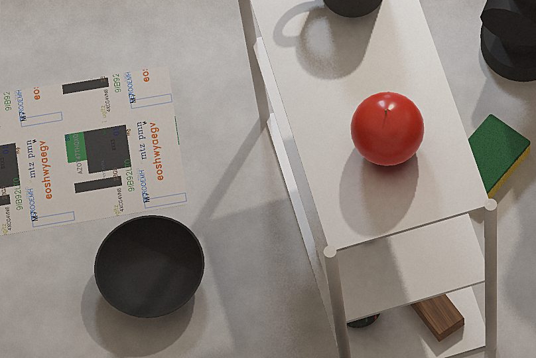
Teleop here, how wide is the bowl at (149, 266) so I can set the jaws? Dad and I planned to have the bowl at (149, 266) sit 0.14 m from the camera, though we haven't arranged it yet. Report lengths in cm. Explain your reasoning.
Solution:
Depth ≈ 338.1 cm
Edges: (94, 266), (203, 266)
Apparent size = 203 - 94 = 109 px
Focal length ≈ 2600 px
Physical size = depth * apparent size / focal length = 338.1 * 109 / 2600 = 14.2 cm
